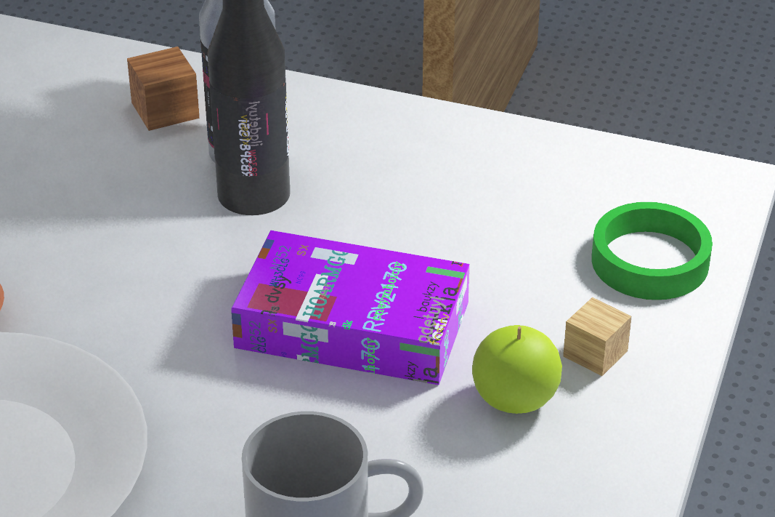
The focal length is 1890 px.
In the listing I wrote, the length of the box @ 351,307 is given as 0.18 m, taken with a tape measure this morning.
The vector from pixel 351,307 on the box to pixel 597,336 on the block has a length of 0.2 m.
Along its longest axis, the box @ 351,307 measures 0.18 m.
